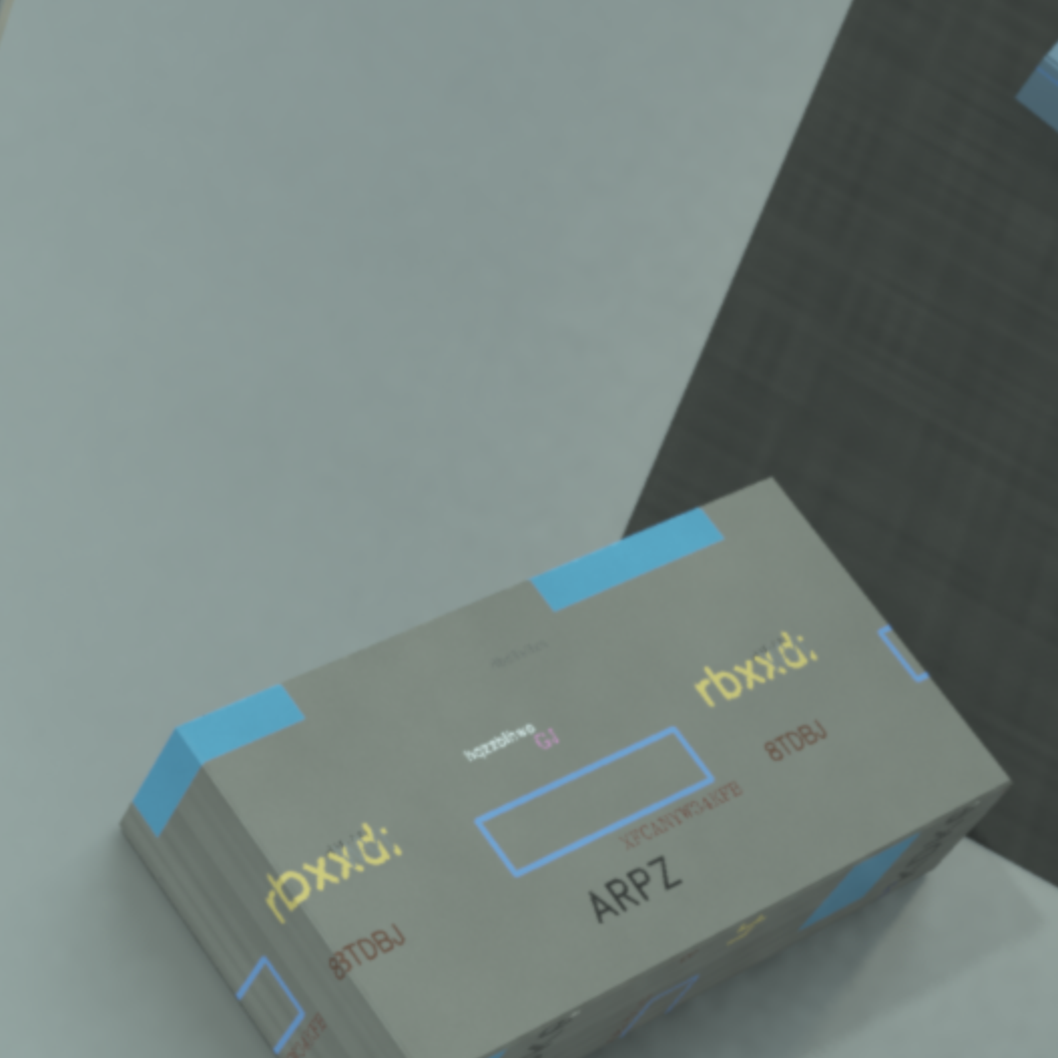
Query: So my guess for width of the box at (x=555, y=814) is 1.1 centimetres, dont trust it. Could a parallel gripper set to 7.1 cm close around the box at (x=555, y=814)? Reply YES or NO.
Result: NO.
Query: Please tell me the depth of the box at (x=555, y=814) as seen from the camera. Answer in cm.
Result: 72.3
